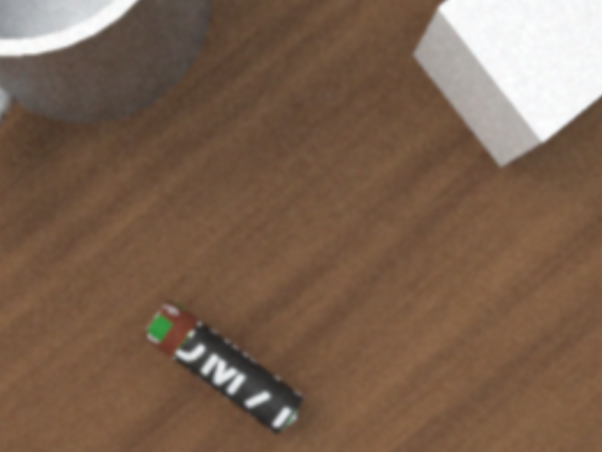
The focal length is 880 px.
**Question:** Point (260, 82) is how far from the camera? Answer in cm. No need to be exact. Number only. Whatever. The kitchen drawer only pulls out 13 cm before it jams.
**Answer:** 28

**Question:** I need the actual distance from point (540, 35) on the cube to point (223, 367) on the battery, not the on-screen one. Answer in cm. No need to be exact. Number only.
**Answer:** 12

